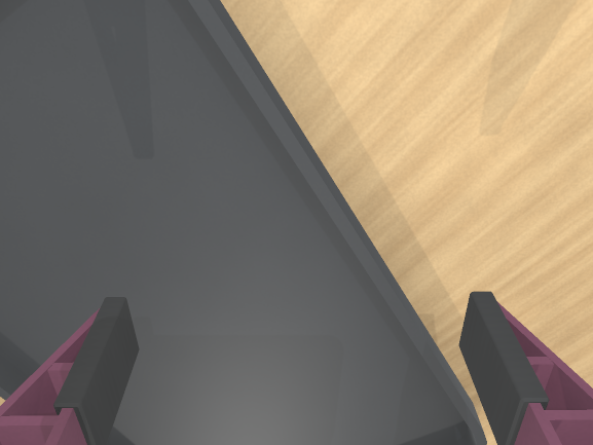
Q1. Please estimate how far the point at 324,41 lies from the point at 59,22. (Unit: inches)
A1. The straight-line distance between the point at 324,41 and the point at 59,22 is 2.5 inches.

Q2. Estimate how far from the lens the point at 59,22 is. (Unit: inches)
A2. The camera sees the point at 59,22 at a depth of 4.7 inches.

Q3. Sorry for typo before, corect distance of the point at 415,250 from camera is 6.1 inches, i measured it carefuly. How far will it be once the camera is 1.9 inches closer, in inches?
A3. It works out to 4.2 inches.

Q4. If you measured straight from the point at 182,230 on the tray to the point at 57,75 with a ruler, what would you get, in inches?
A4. The 3D distance between the point at 182,230 on the tray and the point at 57,75 comes to 2.1 inches.

